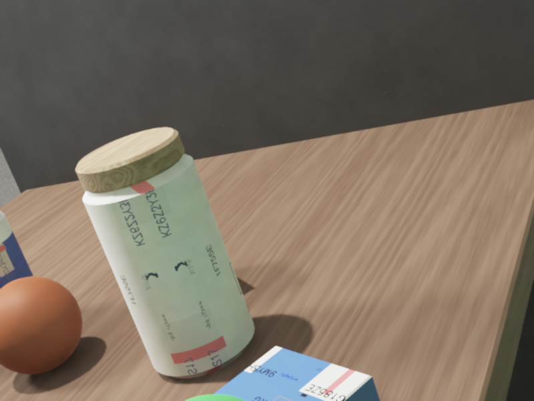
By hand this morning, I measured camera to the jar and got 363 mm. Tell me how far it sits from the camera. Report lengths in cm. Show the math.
Depth = 36.3 cm (as stated)
There's nothing to calculate: the depth is 36.3 cm.
